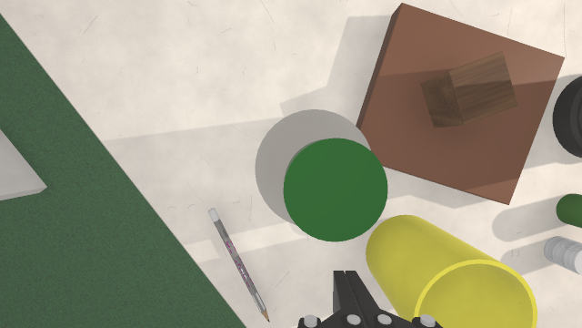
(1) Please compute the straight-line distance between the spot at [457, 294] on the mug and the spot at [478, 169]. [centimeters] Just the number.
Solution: 11.8
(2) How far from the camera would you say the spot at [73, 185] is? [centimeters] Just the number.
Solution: 119.3
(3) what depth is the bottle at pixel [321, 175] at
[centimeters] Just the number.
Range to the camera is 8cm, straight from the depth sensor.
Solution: 8
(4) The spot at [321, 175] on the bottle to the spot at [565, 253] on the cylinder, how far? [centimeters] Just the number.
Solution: 36.6
